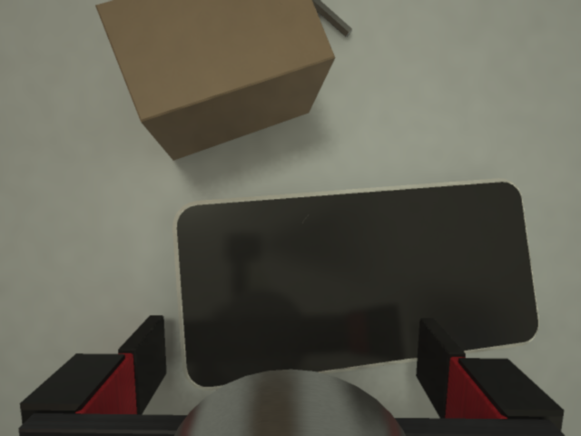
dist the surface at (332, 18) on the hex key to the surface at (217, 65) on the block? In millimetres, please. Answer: 83 millimeters
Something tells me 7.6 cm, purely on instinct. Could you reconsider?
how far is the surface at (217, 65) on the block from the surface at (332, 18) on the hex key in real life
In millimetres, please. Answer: 83 millimeters
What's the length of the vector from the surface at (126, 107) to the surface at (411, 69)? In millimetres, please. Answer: 133 millimeters
